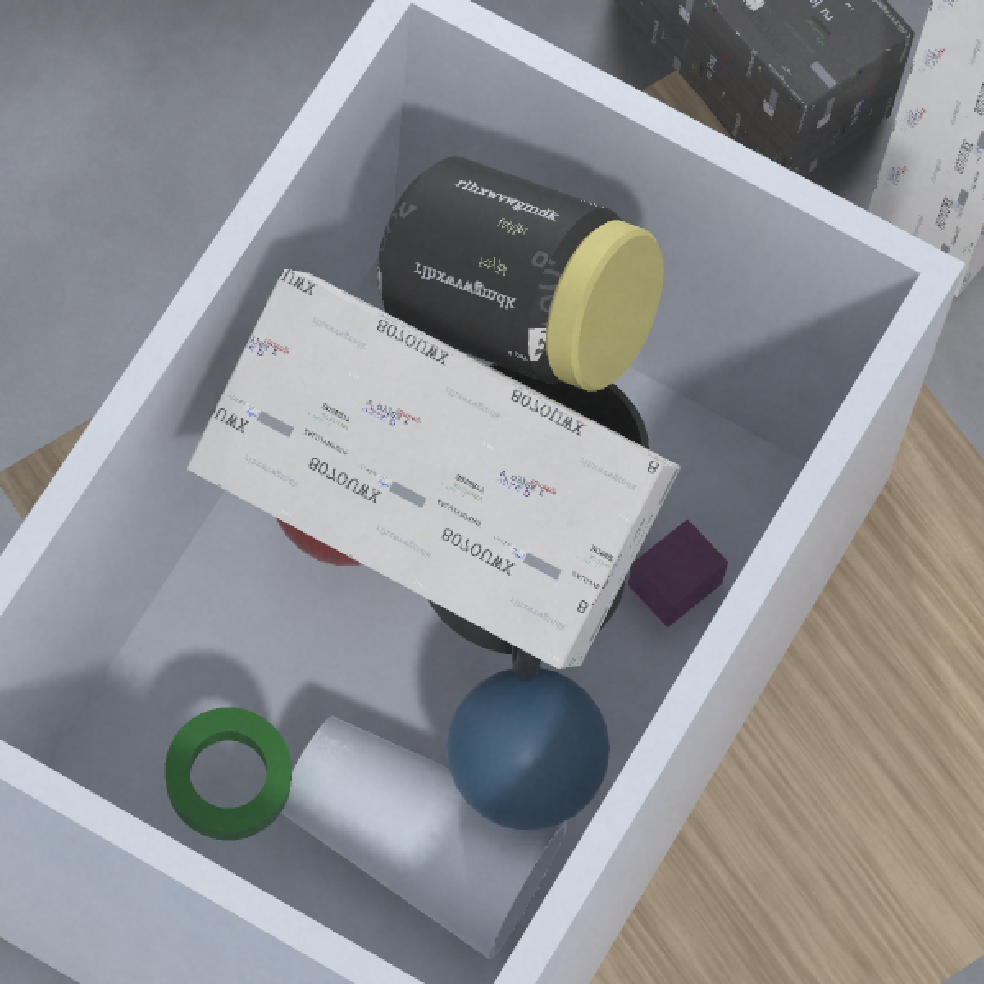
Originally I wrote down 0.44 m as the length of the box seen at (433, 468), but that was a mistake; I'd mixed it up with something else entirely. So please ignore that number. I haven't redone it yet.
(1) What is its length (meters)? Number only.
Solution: 0.17
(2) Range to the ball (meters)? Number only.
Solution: 1.81
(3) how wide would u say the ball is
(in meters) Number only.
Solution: 0.07
